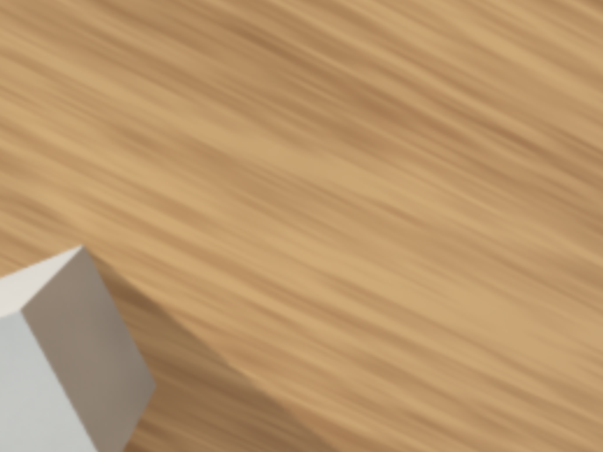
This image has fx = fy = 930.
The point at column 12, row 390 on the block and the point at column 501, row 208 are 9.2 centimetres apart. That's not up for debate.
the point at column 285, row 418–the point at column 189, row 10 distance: 8.3 centimetres.
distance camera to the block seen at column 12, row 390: 15.7 centimetres.
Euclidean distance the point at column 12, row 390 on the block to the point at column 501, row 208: 9.2 centimetres.
